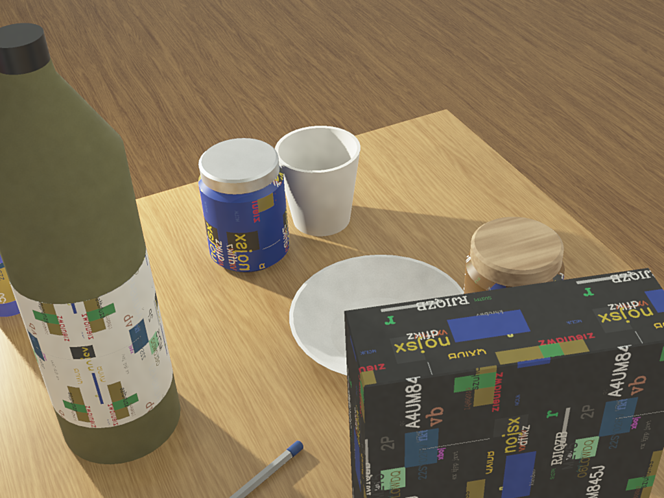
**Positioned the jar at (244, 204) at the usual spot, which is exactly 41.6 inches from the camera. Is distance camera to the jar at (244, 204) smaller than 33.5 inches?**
No.

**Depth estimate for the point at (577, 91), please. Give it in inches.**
147.3

